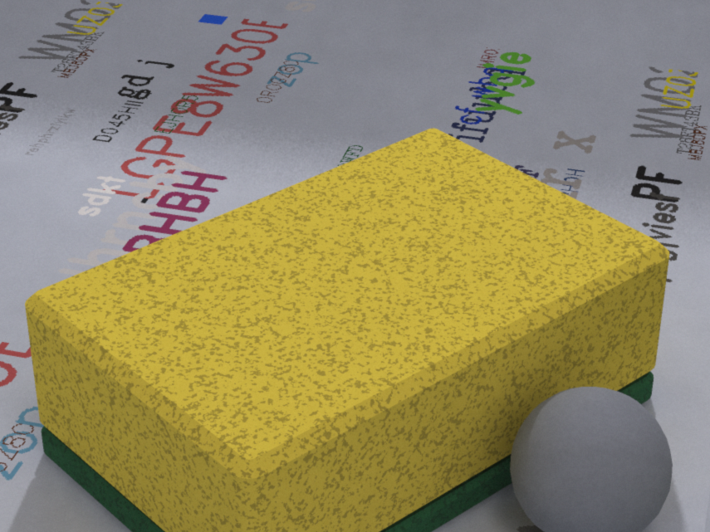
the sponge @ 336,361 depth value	25.4 centimetres
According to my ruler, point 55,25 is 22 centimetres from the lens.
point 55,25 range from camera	22 centimetres
